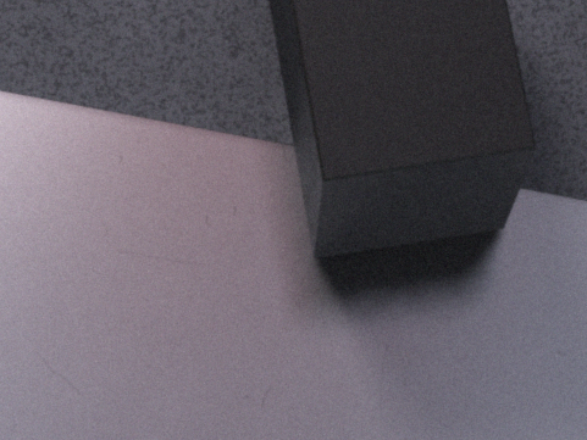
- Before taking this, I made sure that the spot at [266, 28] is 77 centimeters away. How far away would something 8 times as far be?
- 616 centimeters.
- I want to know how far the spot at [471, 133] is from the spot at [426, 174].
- 1.8 centimeters.
